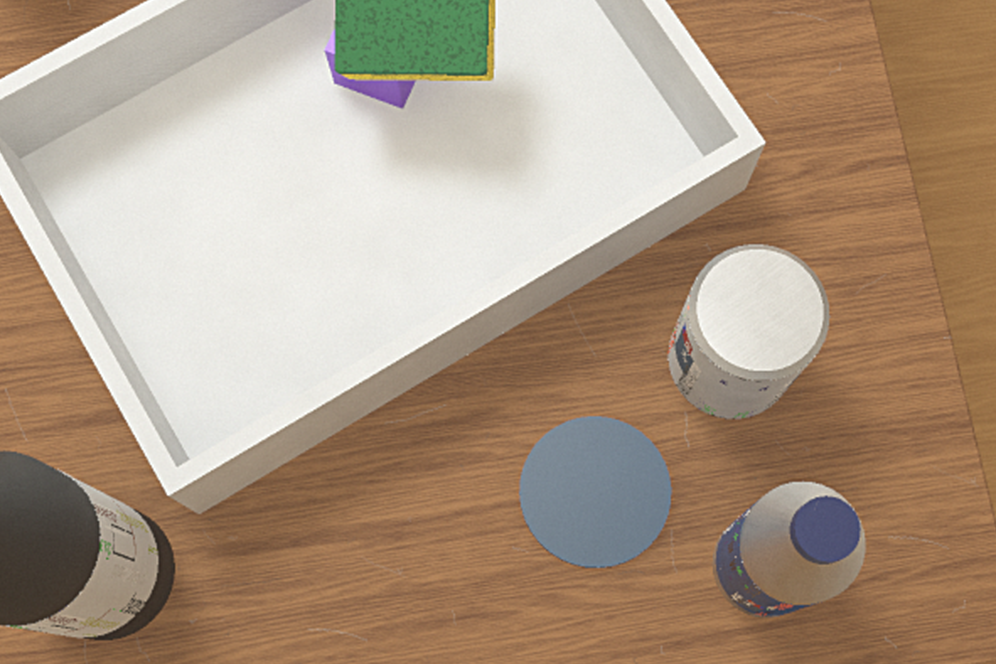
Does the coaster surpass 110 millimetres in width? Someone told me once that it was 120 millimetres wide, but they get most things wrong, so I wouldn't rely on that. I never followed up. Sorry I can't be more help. No.
